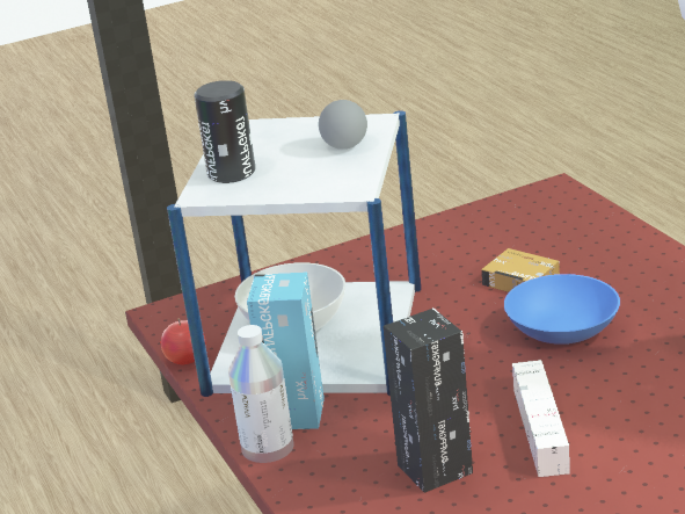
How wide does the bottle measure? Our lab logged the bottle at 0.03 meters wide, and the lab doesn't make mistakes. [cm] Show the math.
Real span ~ 3.0 cm (from the question)
There's nothing to calculate: the width is 3.0 cm.
